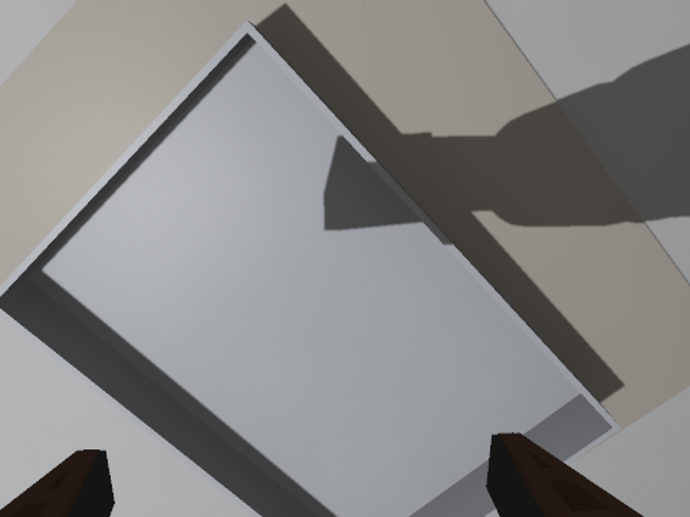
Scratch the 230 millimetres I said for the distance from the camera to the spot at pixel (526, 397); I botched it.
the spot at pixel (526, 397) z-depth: 277 millimetres
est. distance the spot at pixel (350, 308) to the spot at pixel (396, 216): 48 millimetres
